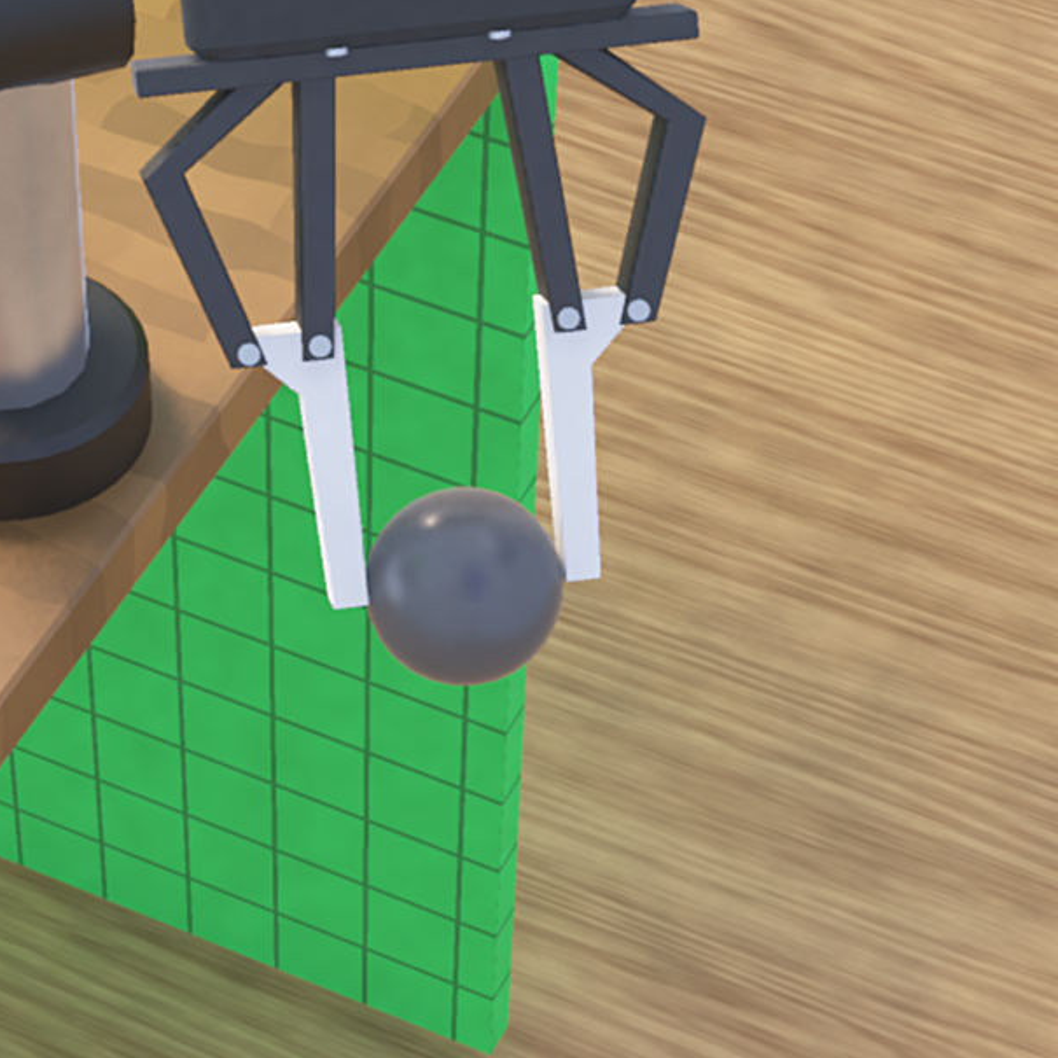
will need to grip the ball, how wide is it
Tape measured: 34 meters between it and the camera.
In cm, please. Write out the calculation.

34 meters can't be right, so I'll go by the picture.
Distance ≈ 85.8 cm
Opposite edges: (368, 586), (562, 586)
Size in pixels = 562 - 368 = 194 px
Focal length ≈ 4040 px
Actual size = distance × size in pixels / focal length = 85.8 × 194 / 4040 = 4.1 cm
